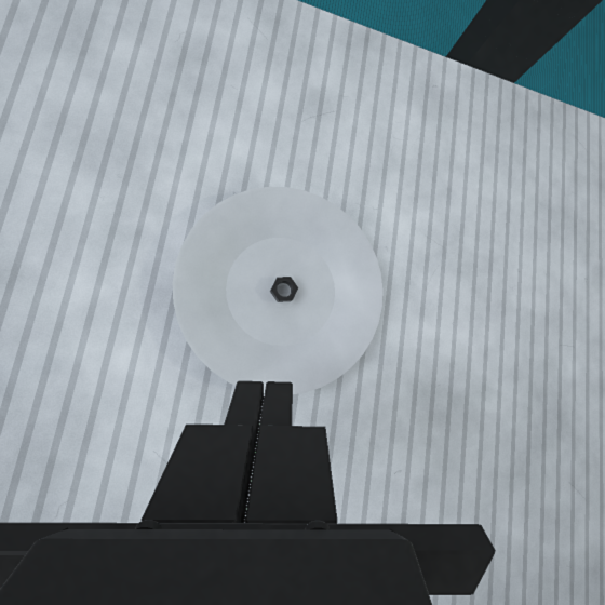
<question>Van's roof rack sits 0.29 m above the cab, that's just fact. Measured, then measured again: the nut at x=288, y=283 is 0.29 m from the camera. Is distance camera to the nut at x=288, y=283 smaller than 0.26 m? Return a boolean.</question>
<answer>False</answer>
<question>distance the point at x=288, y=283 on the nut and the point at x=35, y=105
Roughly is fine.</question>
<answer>0.31 m.</answer>
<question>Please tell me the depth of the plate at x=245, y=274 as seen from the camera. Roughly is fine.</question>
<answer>0.29 m.</answer>
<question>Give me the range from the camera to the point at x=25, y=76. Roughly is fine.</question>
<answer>0.27 m.</answer>
